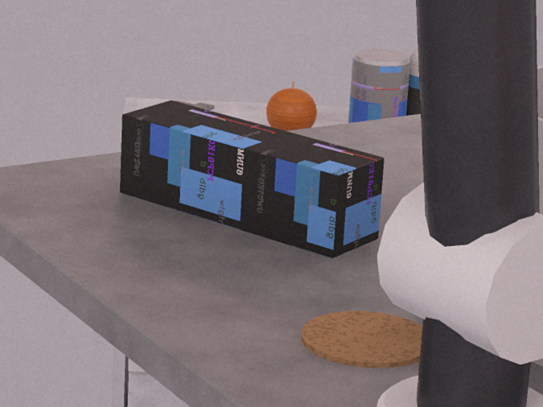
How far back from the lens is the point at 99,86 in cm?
516.7 cm
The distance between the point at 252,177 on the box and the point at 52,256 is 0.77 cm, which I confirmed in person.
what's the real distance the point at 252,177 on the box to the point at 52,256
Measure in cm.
It looks closer to 17.3 cm, so I'd double-check that 0.77 cm.
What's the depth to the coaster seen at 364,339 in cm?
134.7 cm
